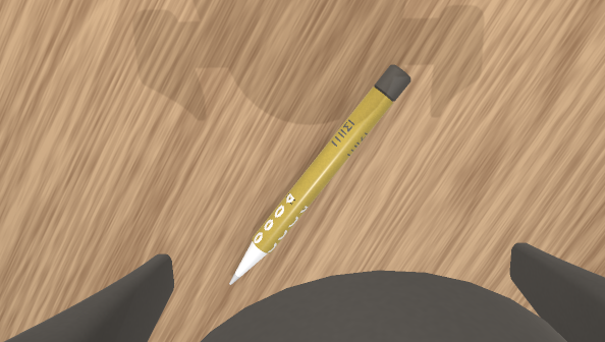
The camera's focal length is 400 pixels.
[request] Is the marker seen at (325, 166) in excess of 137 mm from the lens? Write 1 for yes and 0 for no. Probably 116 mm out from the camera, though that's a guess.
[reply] 1
